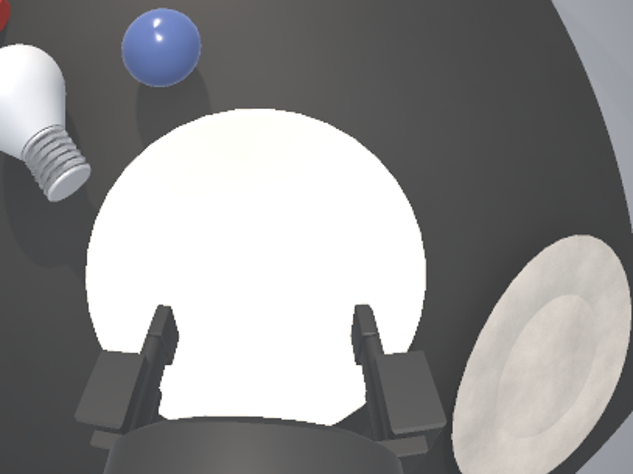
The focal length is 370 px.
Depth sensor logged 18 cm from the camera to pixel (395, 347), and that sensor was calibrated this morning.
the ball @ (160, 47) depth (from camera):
13 cm
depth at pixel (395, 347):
18 cm
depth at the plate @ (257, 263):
18 cm
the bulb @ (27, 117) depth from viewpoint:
12 cm
